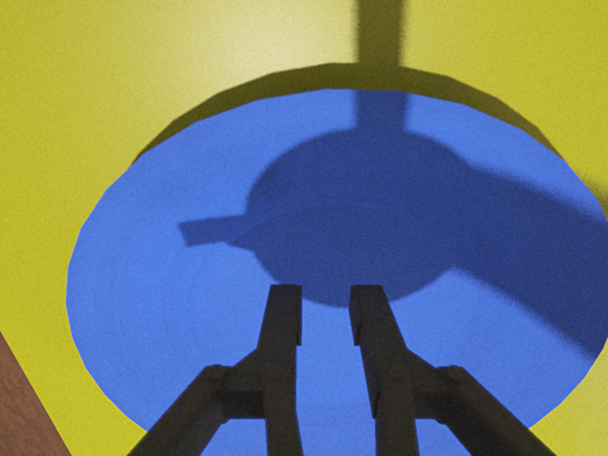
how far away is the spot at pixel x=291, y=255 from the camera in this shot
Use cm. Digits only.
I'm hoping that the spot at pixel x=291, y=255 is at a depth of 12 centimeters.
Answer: 15.6
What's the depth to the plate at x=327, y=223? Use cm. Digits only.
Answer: 14.7
